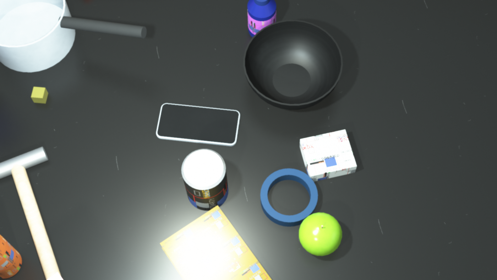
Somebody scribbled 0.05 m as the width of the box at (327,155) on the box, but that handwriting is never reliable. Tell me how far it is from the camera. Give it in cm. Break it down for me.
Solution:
Real size ≈ 8.7 cm
Edge pixels: (304, 161), (351, 150)
Size in the image = √((351 - 304)² + (161 - 150)²) = 48 px
Focal length ≈ 750 px
Depth = focal length · real size / size in the image = 750 · 8.7 / 48 = 135.9 cm
